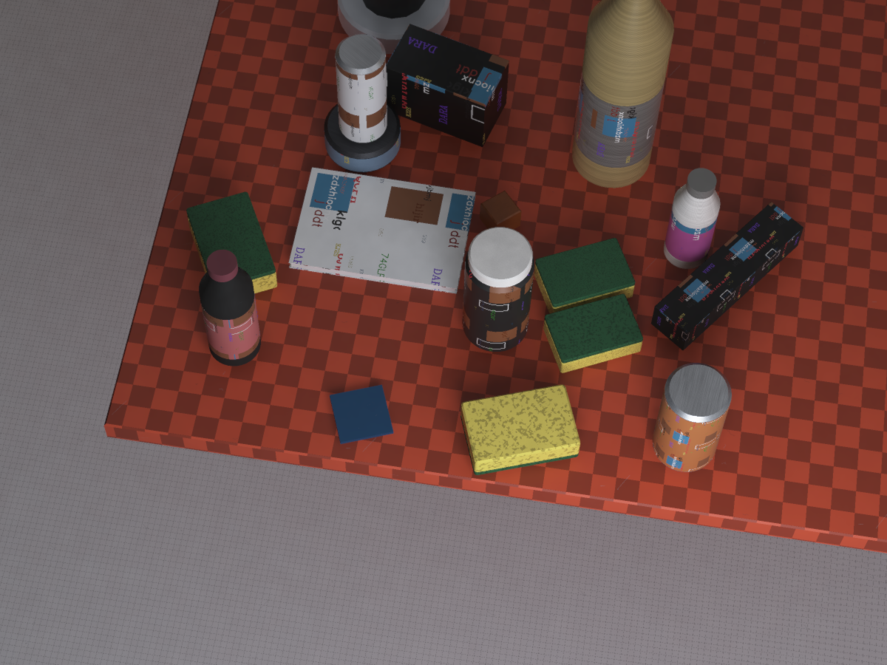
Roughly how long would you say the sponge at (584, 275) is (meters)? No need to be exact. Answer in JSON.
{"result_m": 0.1}
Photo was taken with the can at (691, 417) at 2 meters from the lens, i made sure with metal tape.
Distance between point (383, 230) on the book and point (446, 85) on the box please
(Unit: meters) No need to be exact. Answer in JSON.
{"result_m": 0.2}
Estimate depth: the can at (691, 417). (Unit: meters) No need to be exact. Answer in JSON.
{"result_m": 2}
